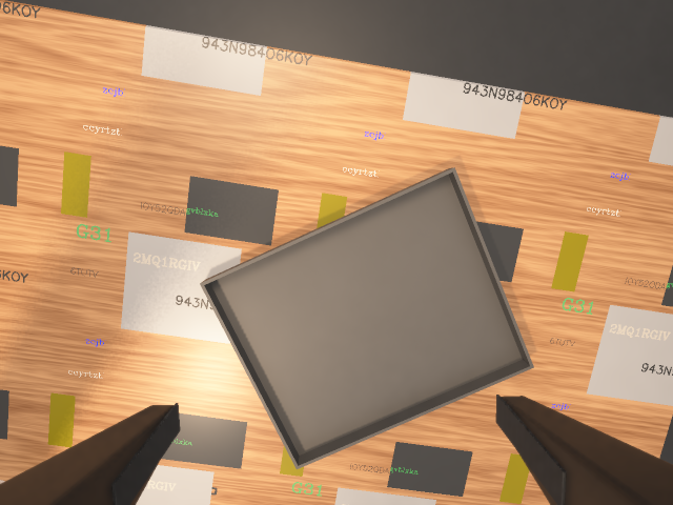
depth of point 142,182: 13.8 inches
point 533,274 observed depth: 14.6 inches
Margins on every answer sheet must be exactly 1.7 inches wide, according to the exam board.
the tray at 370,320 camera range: 14.6 inches
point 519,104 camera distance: 13.7 inches
